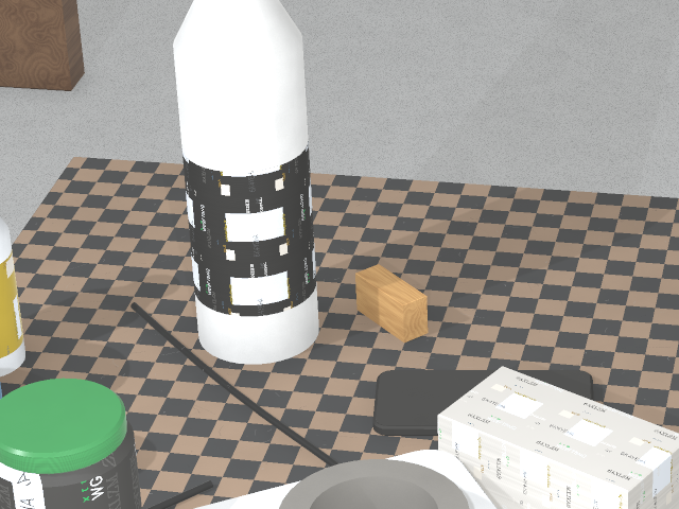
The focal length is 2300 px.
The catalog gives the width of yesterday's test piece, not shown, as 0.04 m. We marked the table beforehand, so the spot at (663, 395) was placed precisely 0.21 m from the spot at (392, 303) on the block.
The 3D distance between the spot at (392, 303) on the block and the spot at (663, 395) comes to 0.21 m.
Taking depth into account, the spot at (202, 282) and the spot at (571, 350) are 0.27 m apart.
